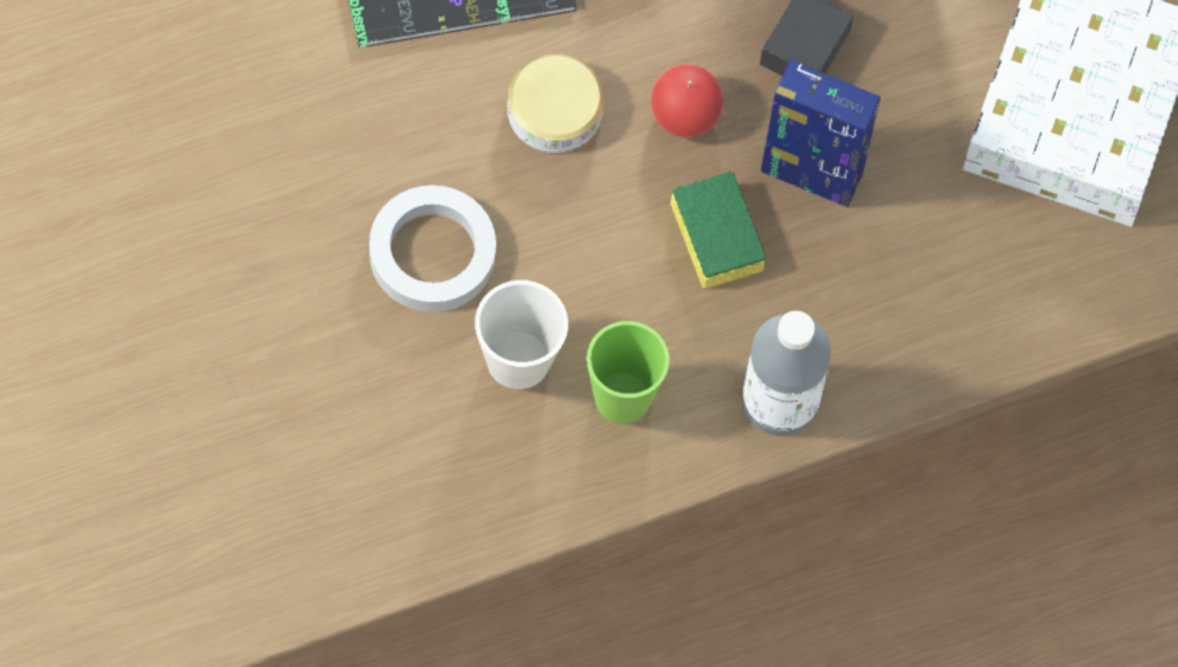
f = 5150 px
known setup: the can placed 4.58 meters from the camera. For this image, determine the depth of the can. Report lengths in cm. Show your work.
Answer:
Depth: about 458.0 cm, as given
There's nothing to calculate: the depth is 458.0 cm.
